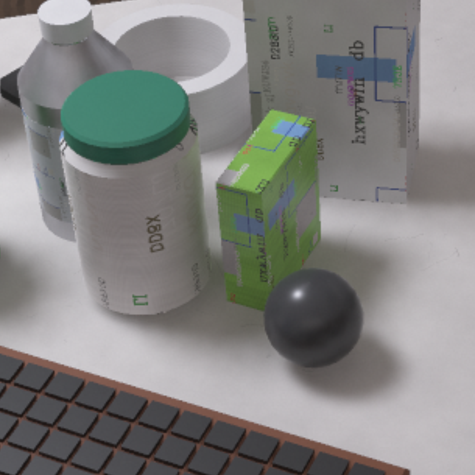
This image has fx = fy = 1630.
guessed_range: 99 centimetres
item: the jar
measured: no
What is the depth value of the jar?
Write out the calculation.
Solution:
Real size ≈ 7.2 cm
Opposite edges: (71, 200), (202, 184)
Apparent size = √((202 - 71)² + (200 - 184)²) = 132 px
Depth = focal length × real size / apparent size = 1630 × 7.2 / 132 = 88.9 cm
